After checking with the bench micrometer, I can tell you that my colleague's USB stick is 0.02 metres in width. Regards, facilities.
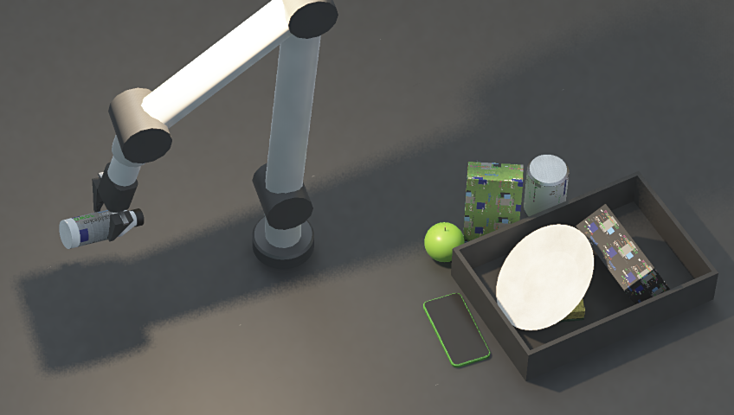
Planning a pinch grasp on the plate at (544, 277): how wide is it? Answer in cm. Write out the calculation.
Depth ≈ 473.8 cm
Edge pixels: (506, 316), (585, 236)
Size in pixels = √((585 - 506)² + (316 - 236)²) = 112 px
Focal length ≈ 2740 px
True size = depth × size in pixels / focal length = 473.8 × 112 / 2740 = 19.4 cm
